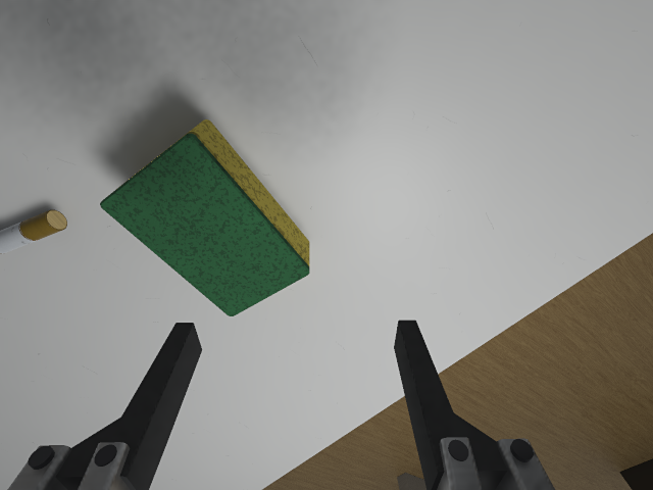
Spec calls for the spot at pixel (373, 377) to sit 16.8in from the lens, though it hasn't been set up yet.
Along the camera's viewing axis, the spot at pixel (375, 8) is 6.5in out.
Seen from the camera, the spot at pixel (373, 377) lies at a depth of 13in.
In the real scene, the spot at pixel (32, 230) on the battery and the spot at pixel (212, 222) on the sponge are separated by 4.9in, point to point.
